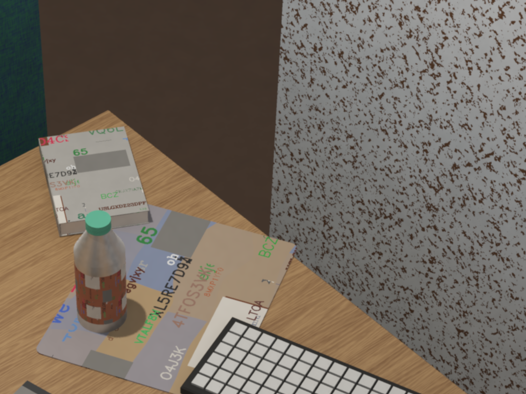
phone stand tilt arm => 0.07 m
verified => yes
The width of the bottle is 0.06 m.
